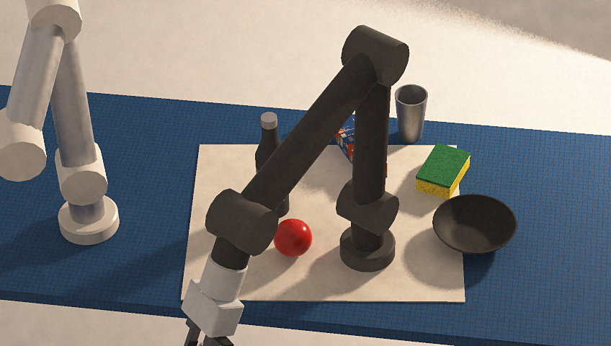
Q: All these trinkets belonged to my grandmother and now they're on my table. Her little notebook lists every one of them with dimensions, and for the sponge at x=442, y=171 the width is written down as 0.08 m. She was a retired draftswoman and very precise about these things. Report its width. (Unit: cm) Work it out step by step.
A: Physical size = 8.0 cm (given)
Answer: 8.0 cm
